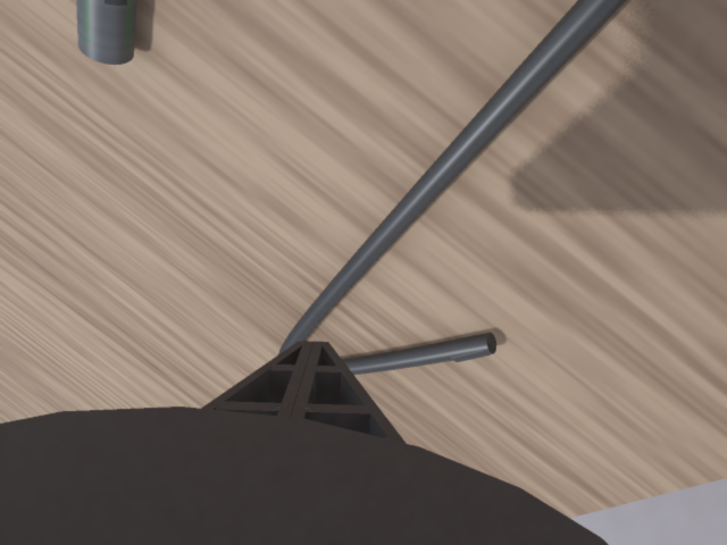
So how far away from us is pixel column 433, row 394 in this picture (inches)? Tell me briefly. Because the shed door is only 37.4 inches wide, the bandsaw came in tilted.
The camera is 7.2 inches from pixel column 433, row 394.

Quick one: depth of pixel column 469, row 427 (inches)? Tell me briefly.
I'd say 7.3 inches.

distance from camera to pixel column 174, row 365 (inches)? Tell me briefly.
It's about 10.4 inches away.

